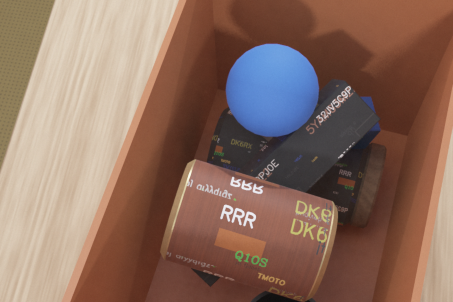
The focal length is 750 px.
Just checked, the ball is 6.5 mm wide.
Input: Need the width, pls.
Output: I think there's been a mix-up: it looks like 6.5 centimeters, not 6.5 mm.
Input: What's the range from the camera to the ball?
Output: Around 50.8 centimeters.
